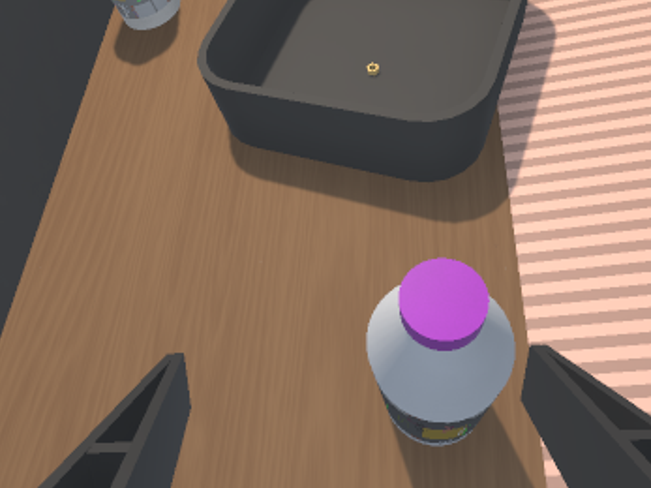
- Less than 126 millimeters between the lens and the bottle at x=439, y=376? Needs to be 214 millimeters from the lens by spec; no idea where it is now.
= No.
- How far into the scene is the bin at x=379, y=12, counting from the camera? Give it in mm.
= 493
